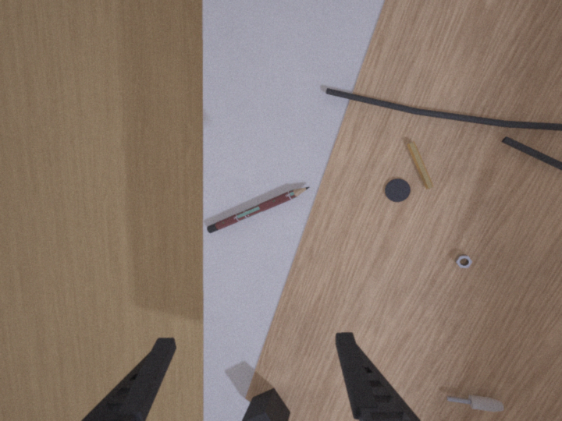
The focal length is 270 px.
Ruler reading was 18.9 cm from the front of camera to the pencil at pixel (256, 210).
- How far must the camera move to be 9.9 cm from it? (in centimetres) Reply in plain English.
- Going by the figure you gave, it's 9 cm.
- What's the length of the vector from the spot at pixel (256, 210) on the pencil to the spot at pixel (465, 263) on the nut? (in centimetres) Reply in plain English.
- Straight line: 13.4 cm.
